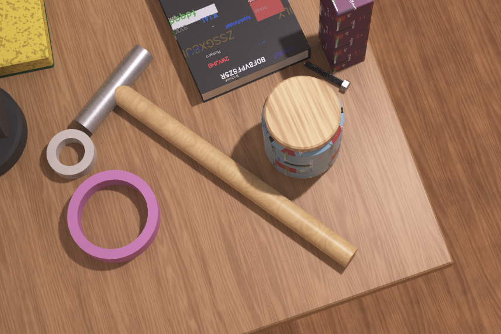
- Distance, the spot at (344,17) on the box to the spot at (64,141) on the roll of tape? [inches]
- about 13.9 inches
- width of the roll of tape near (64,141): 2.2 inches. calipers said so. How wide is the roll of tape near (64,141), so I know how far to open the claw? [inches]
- 2.2 inches
